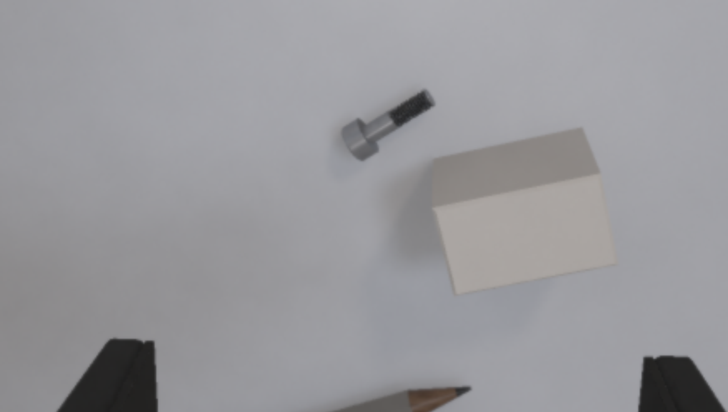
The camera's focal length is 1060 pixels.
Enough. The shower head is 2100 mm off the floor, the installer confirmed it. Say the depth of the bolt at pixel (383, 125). Close to 300 mm.
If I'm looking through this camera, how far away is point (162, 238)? Estimated at 328 mm.
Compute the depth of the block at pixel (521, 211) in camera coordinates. Close to 275 mm.
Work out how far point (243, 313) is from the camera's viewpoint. I'd estimate 336 mm.
